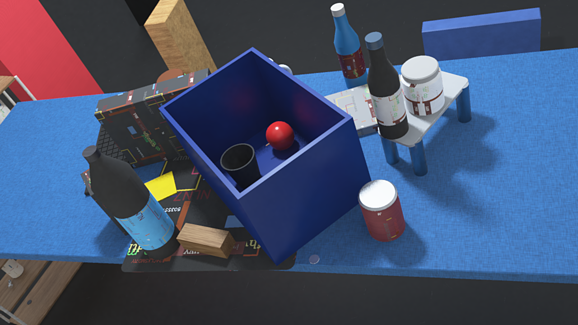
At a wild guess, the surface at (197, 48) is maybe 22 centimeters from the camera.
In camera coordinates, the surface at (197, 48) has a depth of 261 centimeters.
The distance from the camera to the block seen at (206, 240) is 114 centimeters.
